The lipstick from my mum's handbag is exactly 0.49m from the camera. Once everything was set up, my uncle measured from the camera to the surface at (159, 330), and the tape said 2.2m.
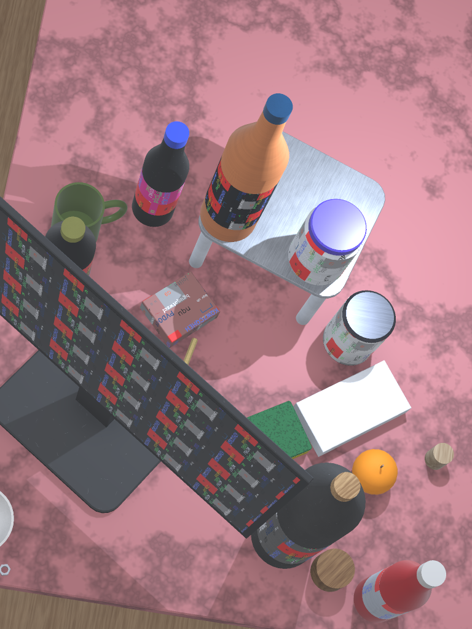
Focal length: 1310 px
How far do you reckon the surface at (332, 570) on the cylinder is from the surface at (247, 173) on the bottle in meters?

0.66m

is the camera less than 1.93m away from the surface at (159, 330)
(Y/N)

N

